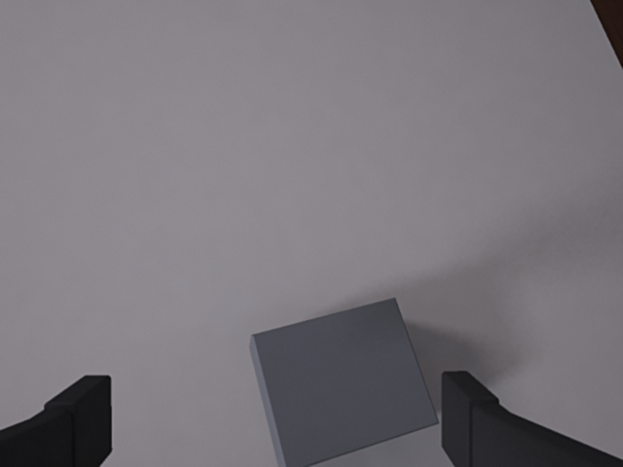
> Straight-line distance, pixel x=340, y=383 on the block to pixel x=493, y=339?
8.6 cm
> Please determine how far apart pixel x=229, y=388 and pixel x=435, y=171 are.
14.8 cm
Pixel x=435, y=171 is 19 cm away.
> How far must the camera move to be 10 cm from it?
9 cm
